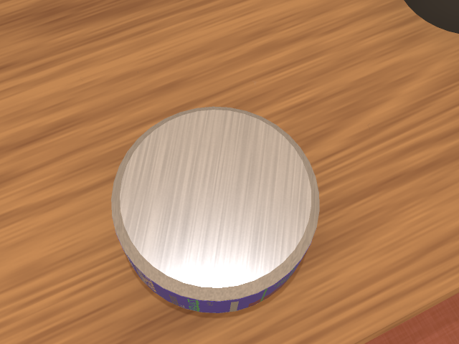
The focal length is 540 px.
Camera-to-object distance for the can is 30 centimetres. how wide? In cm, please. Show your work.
Distance = 30.0 cm (from the question)
Opposite edges: (124, 157), (301, 258)
Size in the image = √((301 − 124)² + (258 − 157)²) = 204 px
Actual size = distance × size in the image ÷ focal length = 30.0 × 204 ÷ 540 = 11.3 cm
